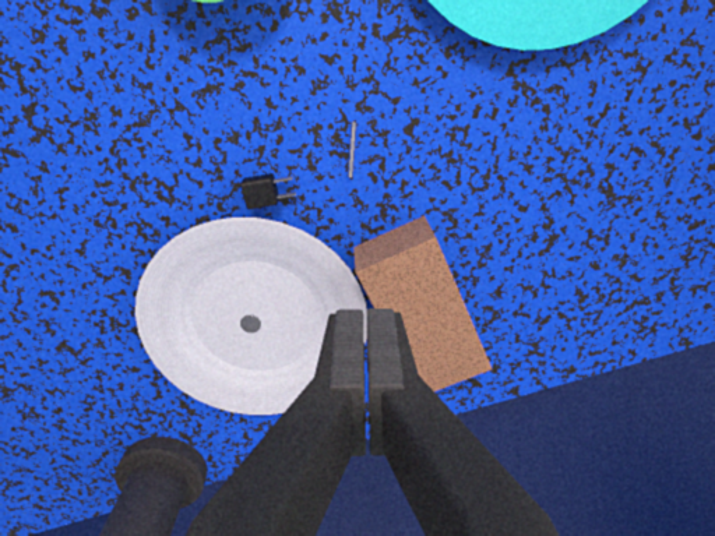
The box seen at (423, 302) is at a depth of 35.7 cm.
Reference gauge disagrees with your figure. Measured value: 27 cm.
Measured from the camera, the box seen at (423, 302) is 27 cm away.
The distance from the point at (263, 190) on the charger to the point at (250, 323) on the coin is 9.7 cm.
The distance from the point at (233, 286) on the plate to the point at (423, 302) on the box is 12.5 cm.
